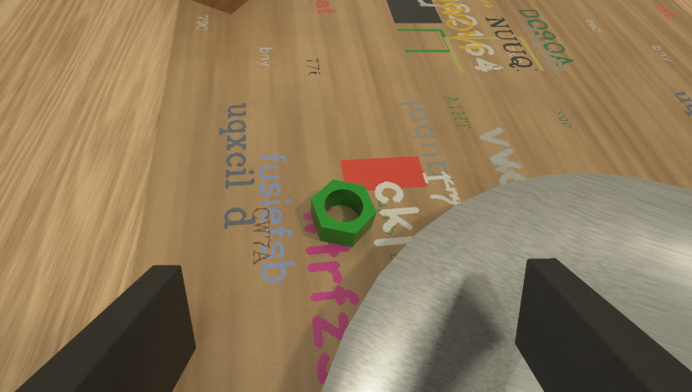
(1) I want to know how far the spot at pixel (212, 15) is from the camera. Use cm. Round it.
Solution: Around 16cm.
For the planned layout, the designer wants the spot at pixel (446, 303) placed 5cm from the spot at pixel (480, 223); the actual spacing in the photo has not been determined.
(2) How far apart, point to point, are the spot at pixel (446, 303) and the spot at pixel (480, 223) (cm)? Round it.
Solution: That's roughly 2cm.
